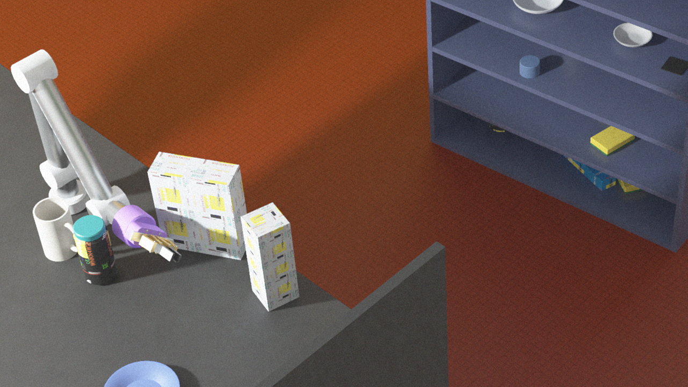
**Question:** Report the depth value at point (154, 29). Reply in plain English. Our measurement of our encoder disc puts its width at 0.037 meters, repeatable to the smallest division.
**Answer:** Seen from the camera, point (154, 29) lies at a depth of 4.9 meters.

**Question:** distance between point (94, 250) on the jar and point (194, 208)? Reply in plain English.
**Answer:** The segment joining point (94, 250) on the jar and point (194, 208) has a length of 0.2 meters.

